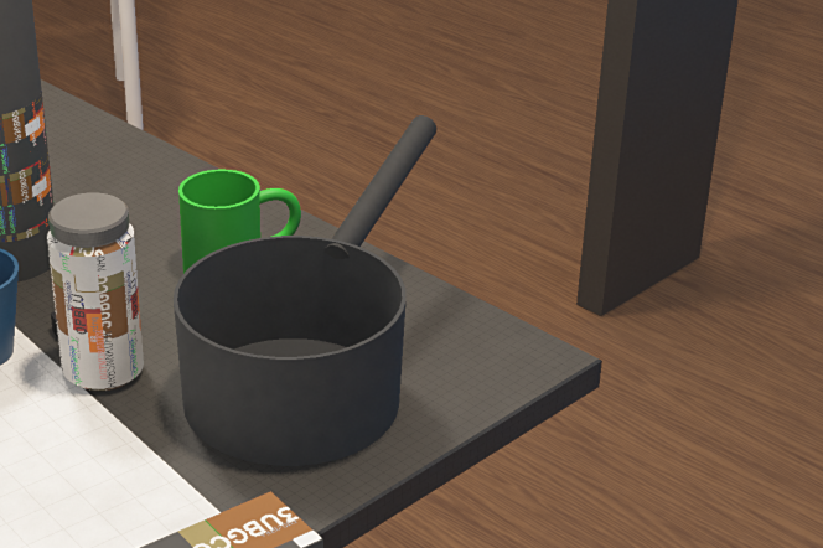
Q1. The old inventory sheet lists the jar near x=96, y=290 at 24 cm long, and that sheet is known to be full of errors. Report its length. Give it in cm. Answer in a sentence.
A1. I make the jar near x=96, y=290 about 15 cm.

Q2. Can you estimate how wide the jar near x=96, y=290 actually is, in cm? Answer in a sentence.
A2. It measures about 6 cm.

